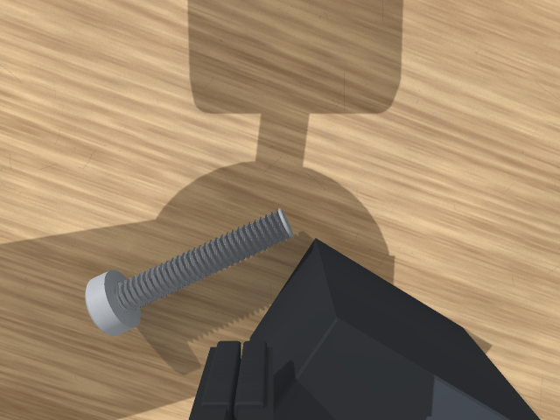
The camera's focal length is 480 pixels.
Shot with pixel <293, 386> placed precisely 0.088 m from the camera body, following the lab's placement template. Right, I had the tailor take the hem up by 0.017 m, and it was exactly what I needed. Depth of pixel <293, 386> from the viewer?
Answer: 0.088 m
